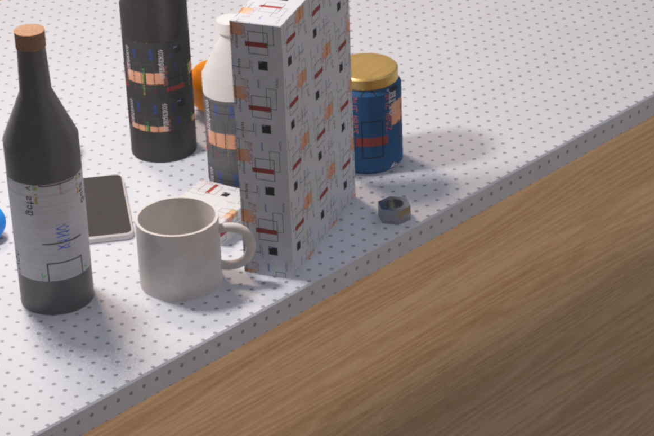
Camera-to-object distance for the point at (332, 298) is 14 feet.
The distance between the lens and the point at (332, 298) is 14 feet.
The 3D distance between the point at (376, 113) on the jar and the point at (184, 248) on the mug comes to 1.2 feet.
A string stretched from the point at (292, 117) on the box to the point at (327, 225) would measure 0.7 feet.
